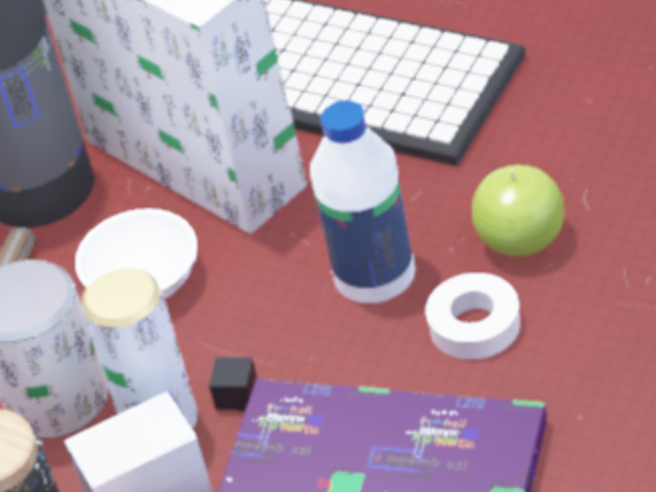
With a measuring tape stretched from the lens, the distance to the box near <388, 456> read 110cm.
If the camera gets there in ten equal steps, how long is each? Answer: 11cm.
